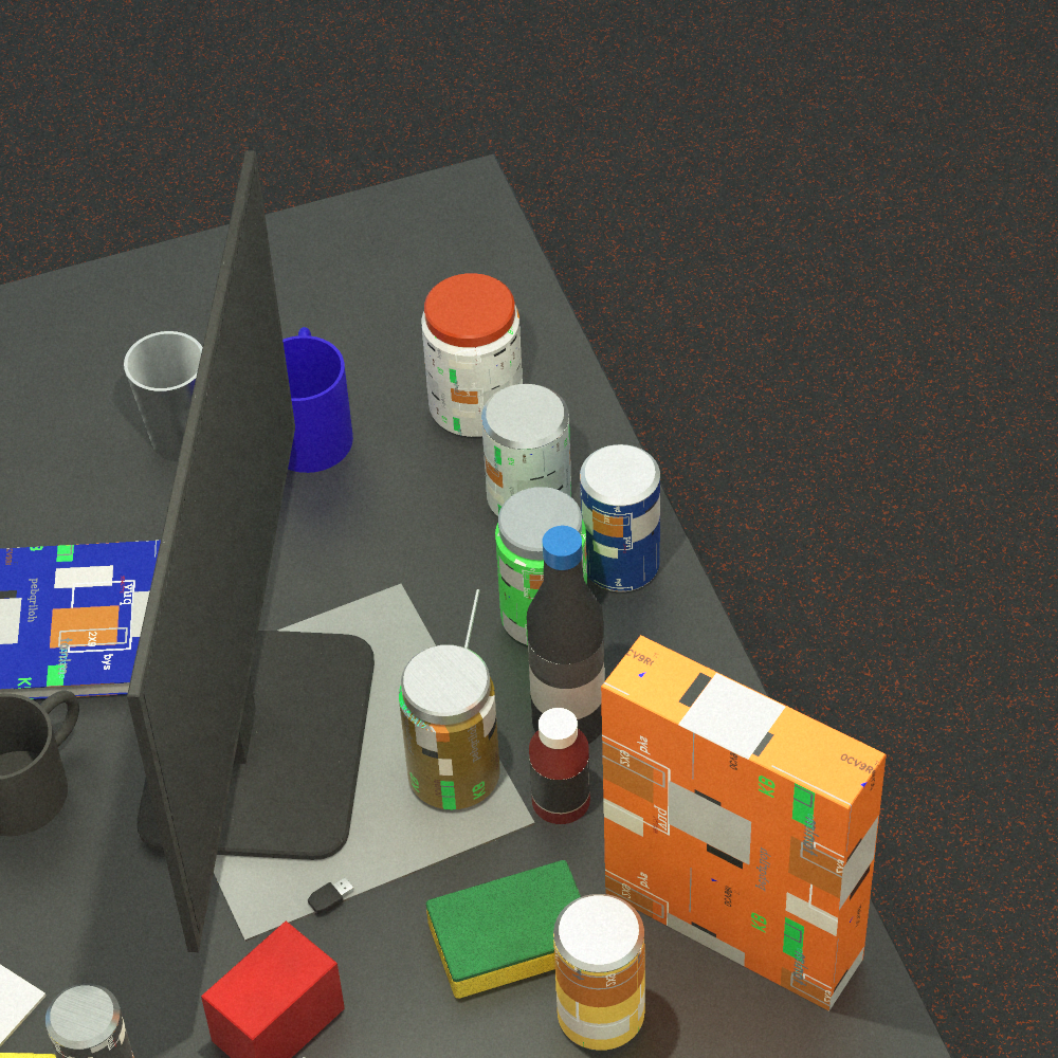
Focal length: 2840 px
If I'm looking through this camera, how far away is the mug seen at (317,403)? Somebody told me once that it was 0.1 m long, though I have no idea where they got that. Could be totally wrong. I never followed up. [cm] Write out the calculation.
Real span ≈ 11.8 cm
Edge pixels: (315, 336), (321, 470)
Span in pixels = √((321 − 315)² + (470 − 336)²) = 134 px
Distance from the camera = focal length × real span / span in pixels = 2840 × 11.8 / 134 = 250.1 cm
